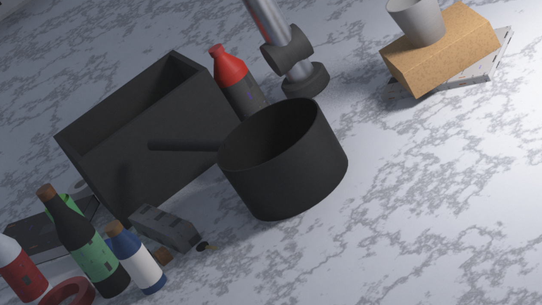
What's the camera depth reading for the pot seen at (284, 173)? Approx. 1.93 m
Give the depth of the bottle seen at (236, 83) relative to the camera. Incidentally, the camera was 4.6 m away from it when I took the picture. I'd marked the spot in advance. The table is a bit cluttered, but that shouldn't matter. 4.6 m
